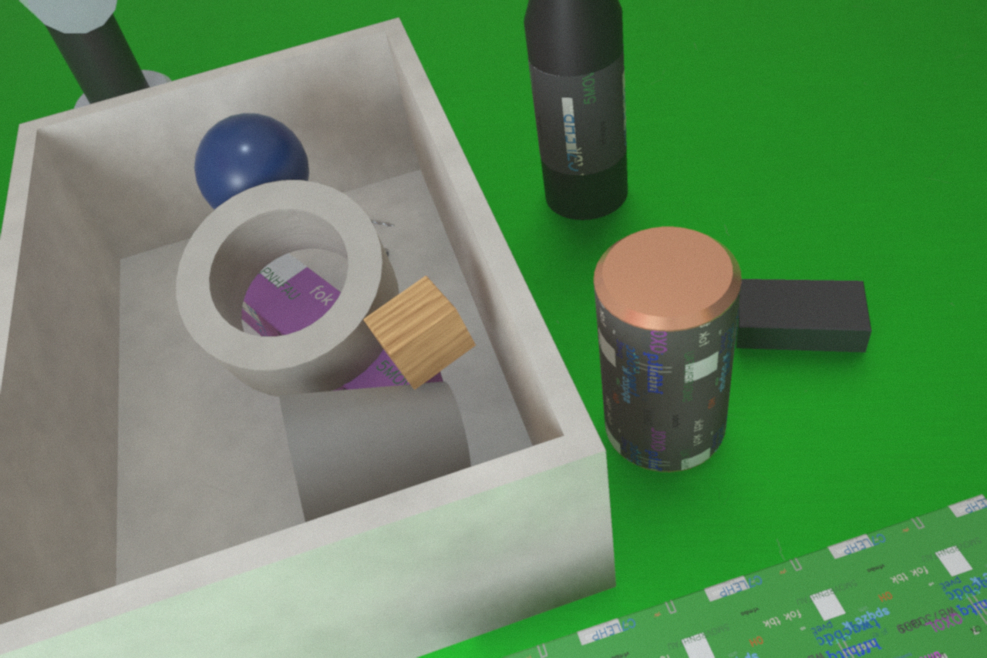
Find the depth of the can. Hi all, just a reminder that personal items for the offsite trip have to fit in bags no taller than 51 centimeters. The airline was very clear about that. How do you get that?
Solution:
Physical size ≈ 6.3 cm
Opposite edges: (599, 342), (734, 356)
Size in the image = √((734 - 599)² + (356 - 342)²) = 136 px
Focal length ≈ 850 px
Depth = focal length × physical size / size in the image = 850 × 6.3 / 136 = 39.4 cm
